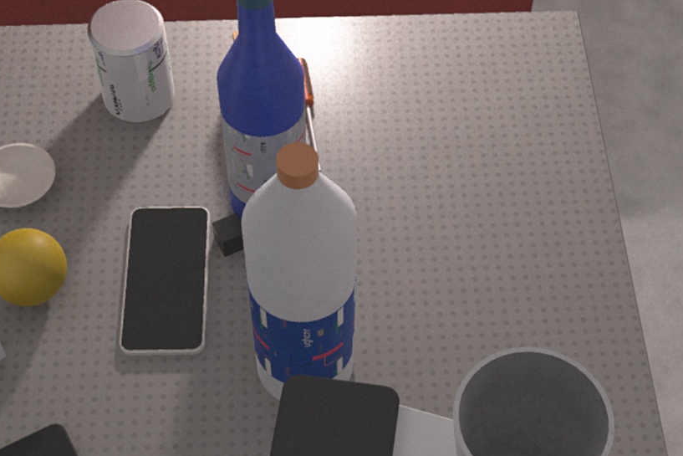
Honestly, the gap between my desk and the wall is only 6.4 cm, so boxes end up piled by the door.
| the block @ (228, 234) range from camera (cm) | 118.5 |
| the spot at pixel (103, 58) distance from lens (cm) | 121.2 |
